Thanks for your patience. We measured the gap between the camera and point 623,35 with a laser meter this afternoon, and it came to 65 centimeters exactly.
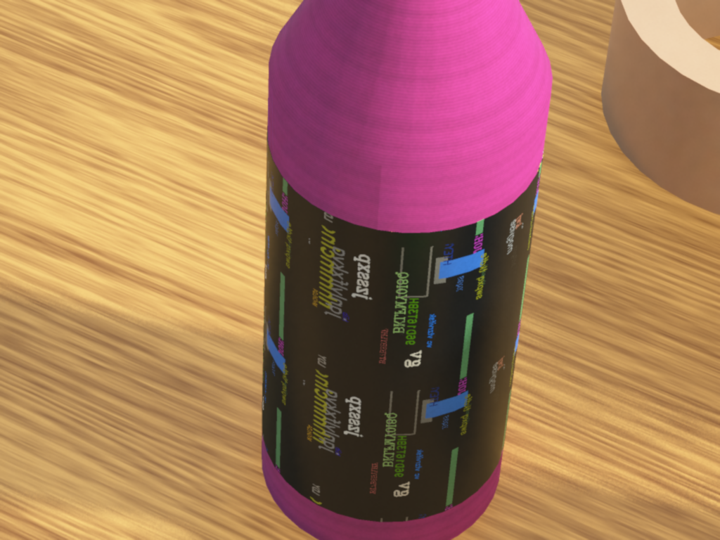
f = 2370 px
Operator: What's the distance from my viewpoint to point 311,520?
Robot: Approx. 56.7 centimeters
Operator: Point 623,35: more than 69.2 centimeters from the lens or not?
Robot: Nope
